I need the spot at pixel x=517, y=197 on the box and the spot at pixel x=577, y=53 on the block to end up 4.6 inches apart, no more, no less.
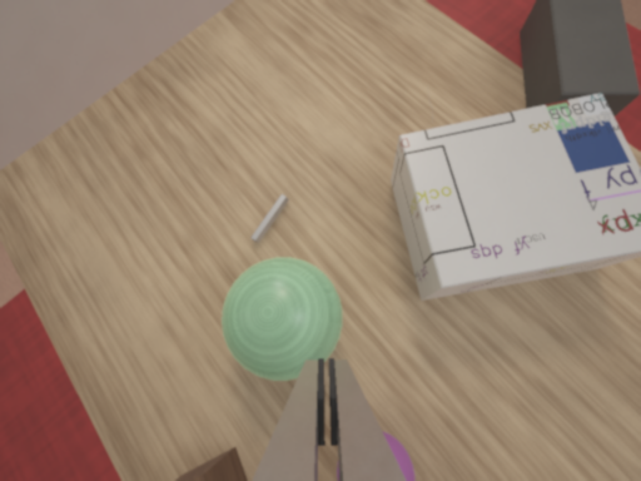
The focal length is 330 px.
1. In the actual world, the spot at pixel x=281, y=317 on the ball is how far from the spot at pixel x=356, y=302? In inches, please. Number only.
3
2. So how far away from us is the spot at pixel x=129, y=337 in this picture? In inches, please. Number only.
9
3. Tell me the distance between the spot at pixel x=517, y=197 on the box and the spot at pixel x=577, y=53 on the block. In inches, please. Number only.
4.5
